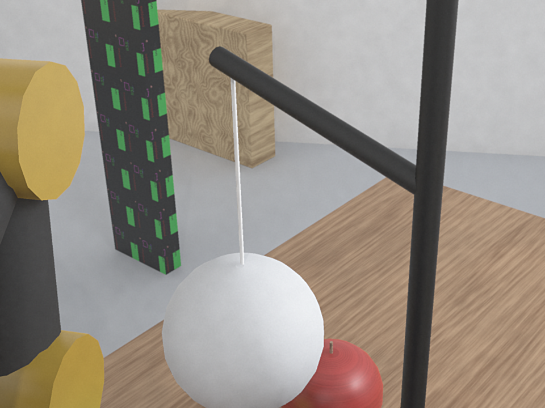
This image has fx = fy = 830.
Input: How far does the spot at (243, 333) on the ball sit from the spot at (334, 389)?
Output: 328 mm
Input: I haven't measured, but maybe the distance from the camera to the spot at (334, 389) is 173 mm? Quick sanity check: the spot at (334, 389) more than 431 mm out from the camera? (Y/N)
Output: Y
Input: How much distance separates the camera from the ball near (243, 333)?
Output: 311 mm
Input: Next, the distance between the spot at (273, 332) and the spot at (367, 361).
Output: 349 mm
